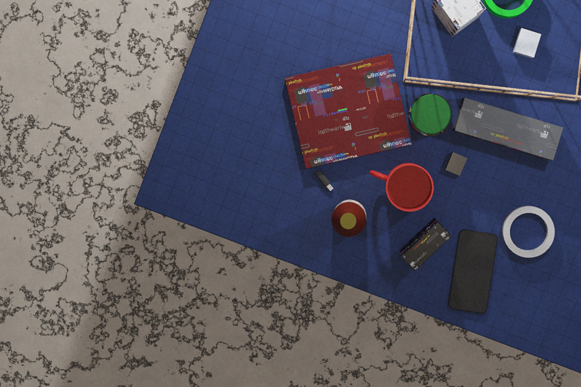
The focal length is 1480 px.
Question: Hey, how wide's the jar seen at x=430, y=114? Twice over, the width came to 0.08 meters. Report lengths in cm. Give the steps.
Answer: Physical span ≈ 8.0 cm (given)
So the width is 8.0 cm.
